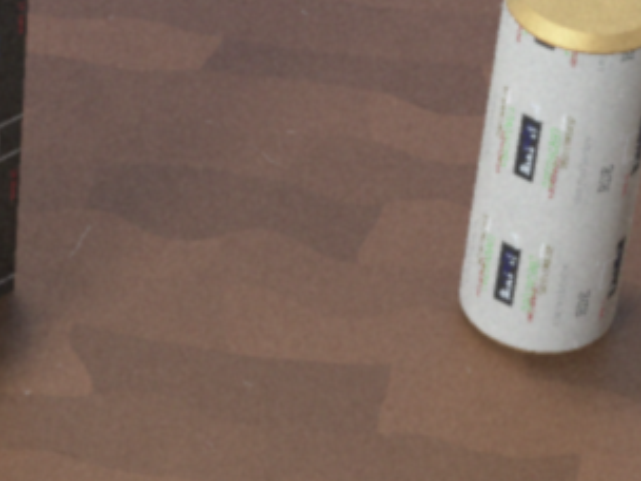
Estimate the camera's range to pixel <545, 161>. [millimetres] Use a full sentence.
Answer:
The camera sees pixel <545, 161> at a depth of 1192 millimetres.
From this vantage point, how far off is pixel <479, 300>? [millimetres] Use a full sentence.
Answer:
The camera is separated from pixel <479, 300> by 1242 millimetres.
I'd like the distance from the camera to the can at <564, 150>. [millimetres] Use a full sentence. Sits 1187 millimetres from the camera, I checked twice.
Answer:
The distance between the lens and the can at <564, 150> is 1187 millimetres.
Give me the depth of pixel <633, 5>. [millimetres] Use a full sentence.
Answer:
Pixel <633, 5> is at a depth of 1176 millimetres.
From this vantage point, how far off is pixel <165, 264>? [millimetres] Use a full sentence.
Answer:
The z-distance from the camera to pixel <165, 264> is 1266 millimetres.
